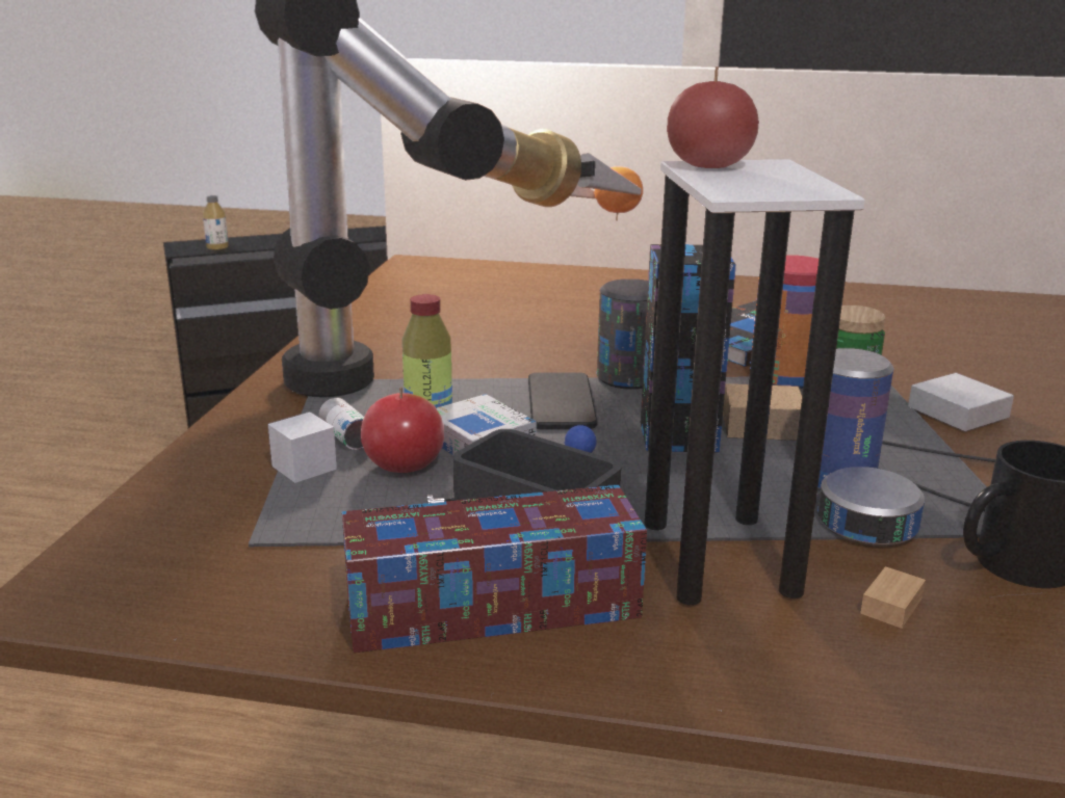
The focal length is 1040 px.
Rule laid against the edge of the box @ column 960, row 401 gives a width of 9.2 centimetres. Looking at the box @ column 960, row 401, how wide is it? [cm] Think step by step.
True span: about 9.2 cm (from the question)
Answer: 9.2 cm
